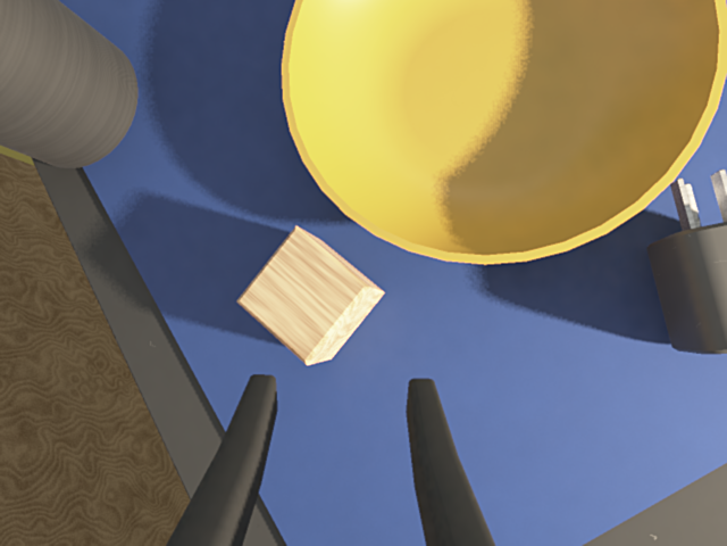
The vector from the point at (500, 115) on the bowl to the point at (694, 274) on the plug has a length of 0.092 m.
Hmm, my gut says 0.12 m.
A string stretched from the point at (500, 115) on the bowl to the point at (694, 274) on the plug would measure 0.092 m.
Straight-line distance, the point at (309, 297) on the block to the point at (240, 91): 0.113 m.
